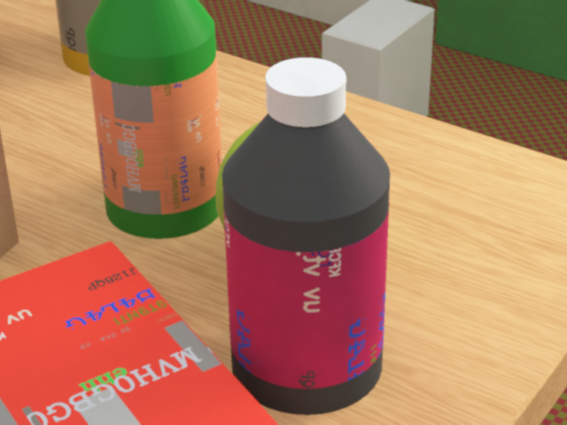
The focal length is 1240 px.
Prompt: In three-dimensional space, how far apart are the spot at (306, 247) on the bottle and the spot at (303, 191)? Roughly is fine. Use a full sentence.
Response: A string stretched from the spot at (306, 247) on the bottle to the spot at (303, 191) would measure 2 centimeters.

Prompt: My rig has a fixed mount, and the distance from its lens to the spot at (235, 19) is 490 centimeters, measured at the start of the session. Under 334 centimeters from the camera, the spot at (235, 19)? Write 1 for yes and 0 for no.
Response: 0

